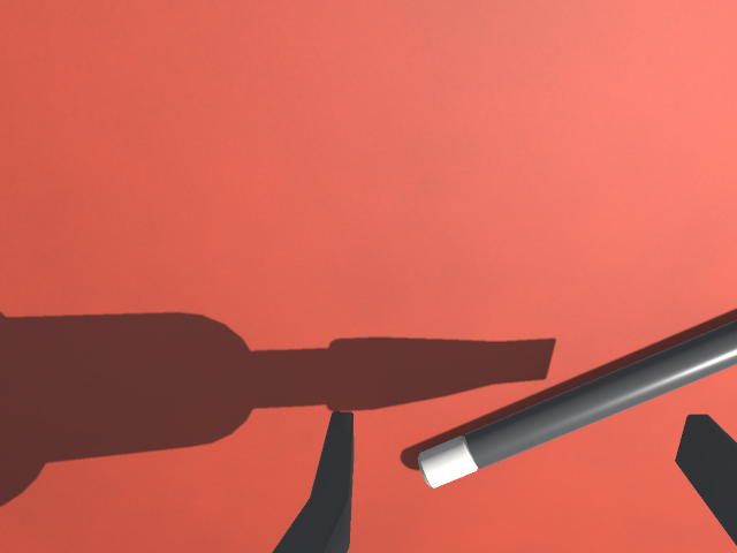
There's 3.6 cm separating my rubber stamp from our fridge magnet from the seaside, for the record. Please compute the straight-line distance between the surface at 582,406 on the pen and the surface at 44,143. About 13.1 cm.
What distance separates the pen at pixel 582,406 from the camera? About 13.7 cm.
